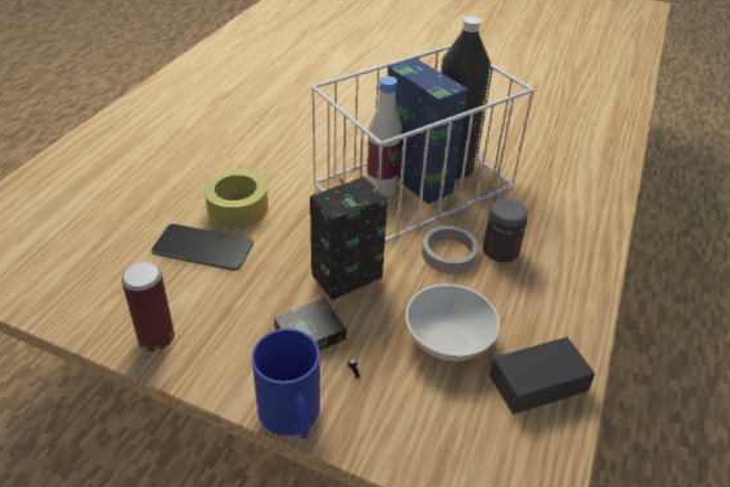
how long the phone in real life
6.3 inches.
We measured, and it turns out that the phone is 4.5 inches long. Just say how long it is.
4.5 inches.
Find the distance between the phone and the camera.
31.8 inches.
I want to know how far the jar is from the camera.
30.3 inches.
